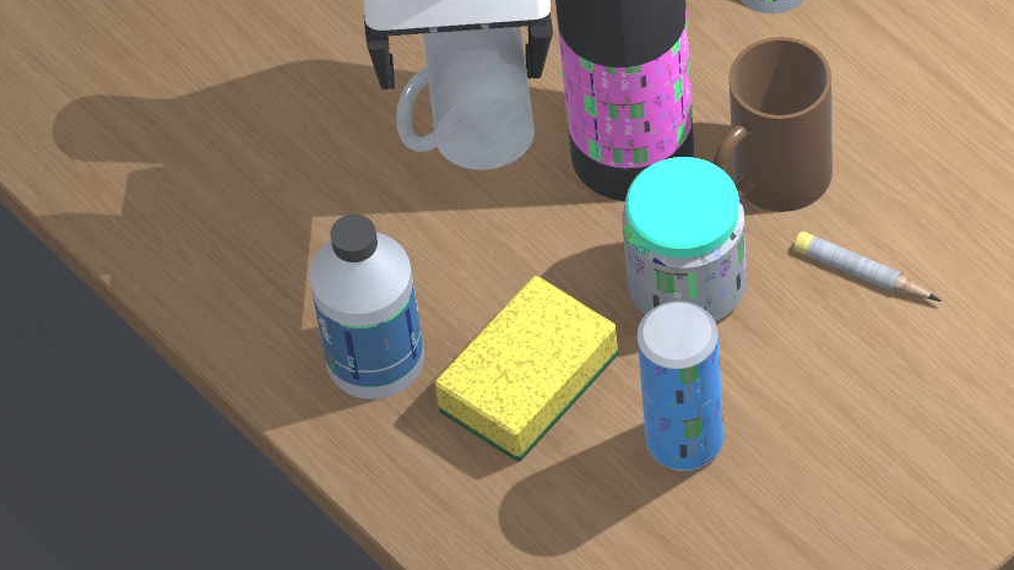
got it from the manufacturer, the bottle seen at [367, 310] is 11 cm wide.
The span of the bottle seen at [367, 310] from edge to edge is 11 cm.
